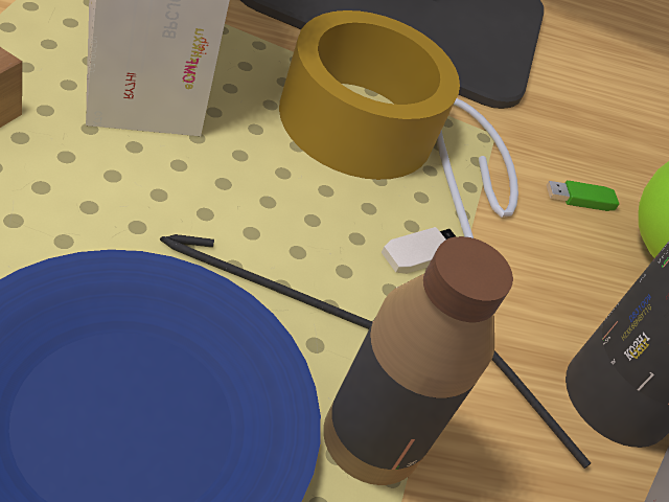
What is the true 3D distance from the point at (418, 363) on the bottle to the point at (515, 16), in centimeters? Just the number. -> 43.2
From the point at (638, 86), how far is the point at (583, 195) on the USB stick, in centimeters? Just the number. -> 17.1
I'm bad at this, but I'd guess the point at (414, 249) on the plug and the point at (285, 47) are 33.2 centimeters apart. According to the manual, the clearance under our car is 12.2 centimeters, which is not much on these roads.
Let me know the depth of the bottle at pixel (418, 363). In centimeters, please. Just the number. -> 32.9
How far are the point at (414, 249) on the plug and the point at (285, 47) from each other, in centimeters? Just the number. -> 18.8
